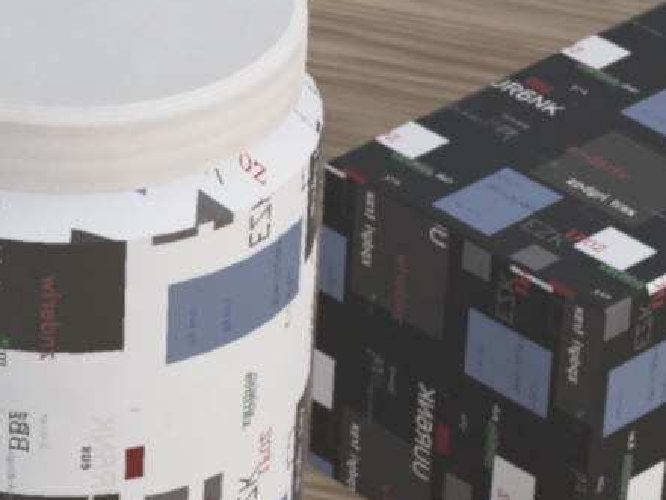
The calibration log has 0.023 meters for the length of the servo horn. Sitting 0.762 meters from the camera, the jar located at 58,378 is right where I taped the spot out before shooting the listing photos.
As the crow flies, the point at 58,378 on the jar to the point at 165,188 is 0.041 meters.
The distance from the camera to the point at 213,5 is 0.774 meters.
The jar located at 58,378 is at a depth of 0.762 meters.
